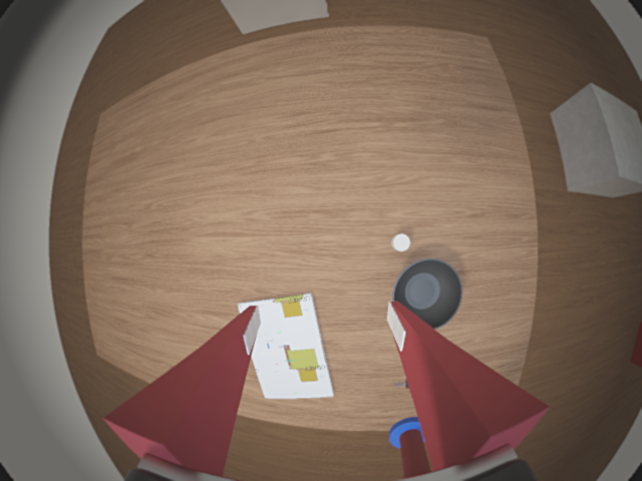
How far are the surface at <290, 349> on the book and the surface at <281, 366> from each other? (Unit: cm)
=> 4.6 centimeters
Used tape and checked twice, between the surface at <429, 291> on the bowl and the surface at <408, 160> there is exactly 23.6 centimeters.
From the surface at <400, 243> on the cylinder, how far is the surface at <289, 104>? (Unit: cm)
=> 34.9 centimeters
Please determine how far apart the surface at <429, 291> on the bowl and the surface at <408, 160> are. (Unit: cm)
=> 23.6 centimeters
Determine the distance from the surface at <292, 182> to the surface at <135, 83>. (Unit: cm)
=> 267 centimeters
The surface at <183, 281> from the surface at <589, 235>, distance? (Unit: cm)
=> 227.1 centimeters
